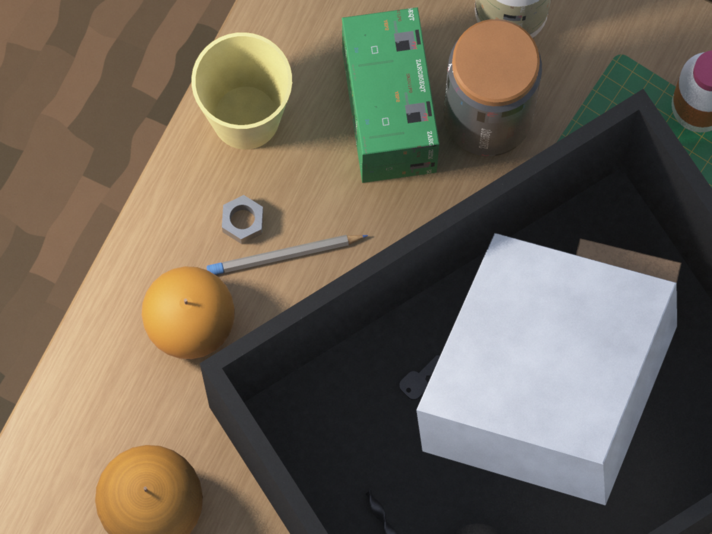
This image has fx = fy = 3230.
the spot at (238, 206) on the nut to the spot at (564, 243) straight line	0.27m
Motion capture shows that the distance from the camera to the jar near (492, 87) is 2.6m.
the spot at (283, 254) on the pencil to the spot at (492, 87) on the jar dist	0.25m
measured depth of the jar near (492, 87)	2.6m
